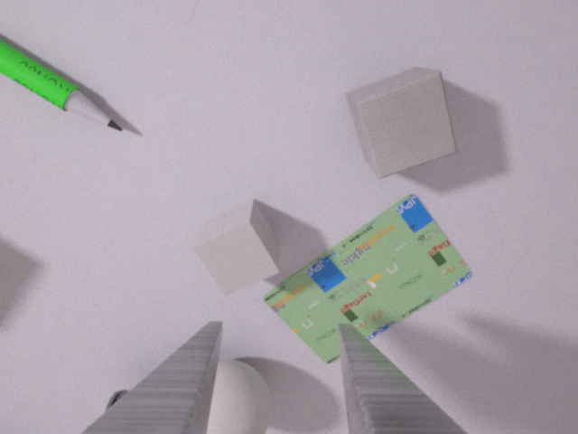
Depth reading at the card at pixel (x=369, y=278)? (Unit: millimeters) 192
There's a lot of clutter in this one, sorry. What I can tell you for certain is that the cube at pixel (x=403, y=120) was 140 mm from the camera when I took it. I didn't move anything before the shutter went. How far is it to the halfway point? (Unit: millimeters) 70
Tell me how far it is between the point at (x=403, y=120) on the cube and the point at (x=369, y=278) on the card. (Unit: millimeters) 86
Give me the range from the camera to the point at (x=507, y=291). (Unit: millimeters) 203
